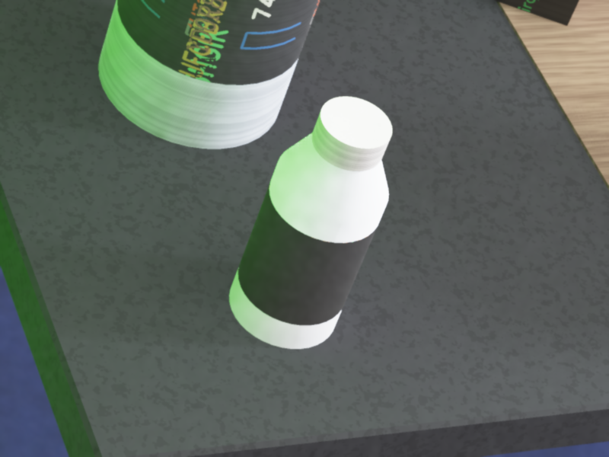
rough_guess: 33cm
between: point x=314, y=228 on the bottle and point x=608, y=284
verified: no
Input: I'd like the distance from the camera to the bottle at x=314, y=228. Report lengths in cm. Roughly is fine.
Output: 95
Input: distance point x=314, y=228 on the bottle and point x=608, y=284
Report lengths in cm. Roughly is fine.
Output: 19
